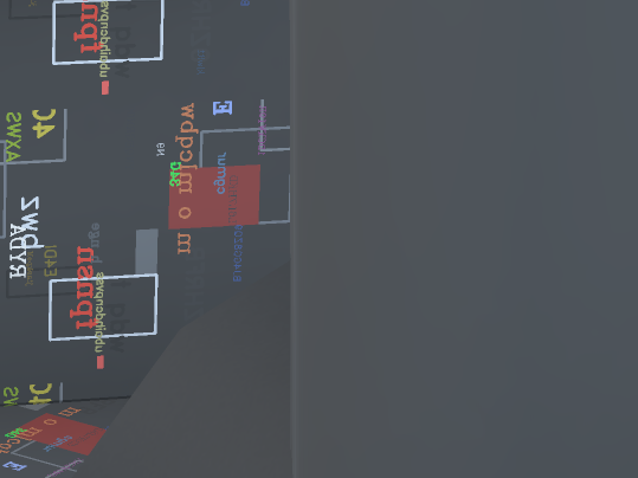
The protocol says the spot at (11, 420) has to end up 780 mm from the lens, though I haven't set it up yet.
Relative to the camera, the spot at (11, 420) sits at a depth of 857 mm.
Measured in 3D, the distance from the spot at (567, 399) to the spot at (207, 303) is 382 mm.
